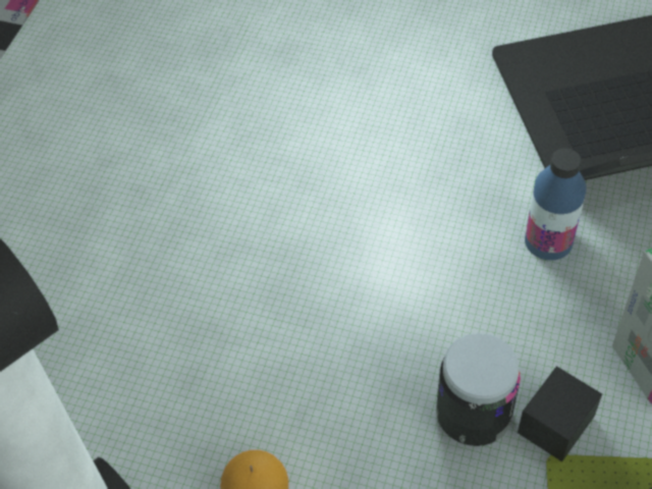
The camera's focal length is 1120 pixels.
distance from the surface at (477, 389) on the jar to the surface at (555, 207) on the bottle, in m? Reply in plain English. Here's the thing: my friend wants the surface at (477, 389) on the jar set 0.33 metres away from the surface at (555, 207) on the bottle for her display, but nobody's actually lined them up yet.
Between the surface at (477, 389) on the jar and the surface at (555, 207) on the bottle, the distance is 0.239 m.

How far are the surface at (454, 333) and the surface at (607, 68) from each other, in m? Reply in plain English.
The direct distance between the surface at (454, 333) and the surface at (607, 68) works out to 0.433 m.

